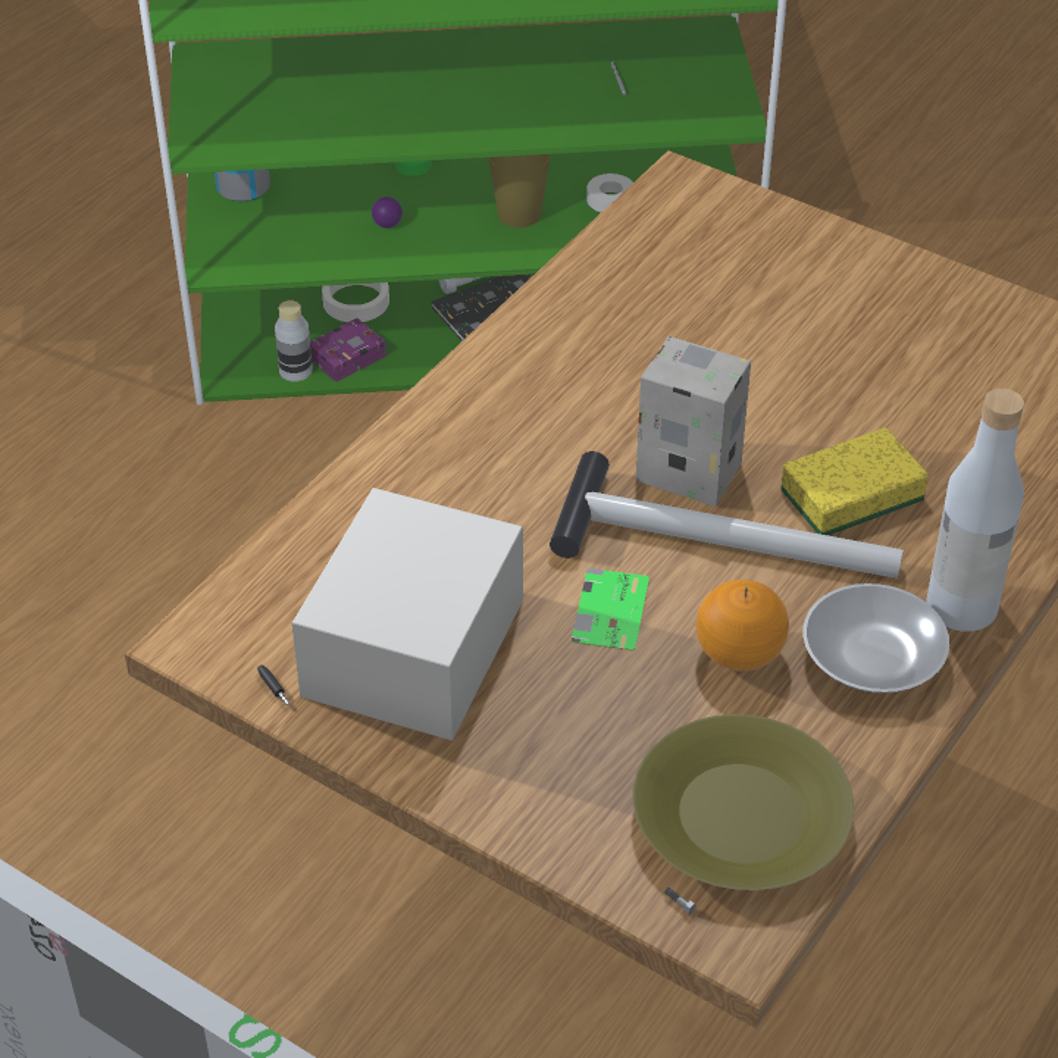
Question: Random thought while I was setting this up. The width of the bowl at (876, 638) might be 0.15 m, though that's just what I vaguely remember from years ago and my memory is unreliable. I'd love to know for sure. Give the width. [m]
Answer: About 0.12 m

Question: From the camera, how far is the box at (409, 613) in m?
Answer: About 1.73 m

